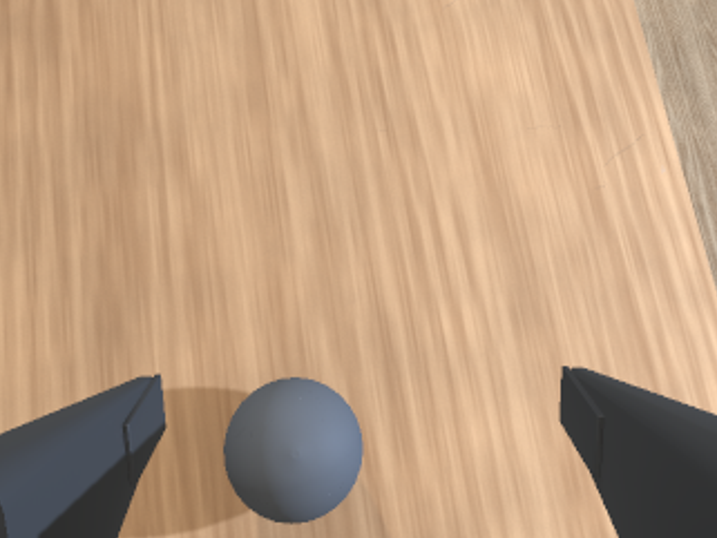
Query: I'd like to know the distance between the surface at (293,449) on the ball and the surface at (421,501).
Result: Approximately 7.9 centimeters.
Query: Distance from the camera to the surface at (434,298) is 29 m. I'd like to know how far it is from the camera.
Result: I think there's been a mix-up: it looks like 29.4 centimeters, not 29 m.
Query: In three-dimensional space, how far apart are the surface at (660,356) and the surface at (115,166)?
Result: Approximately 25.8 centimeters.
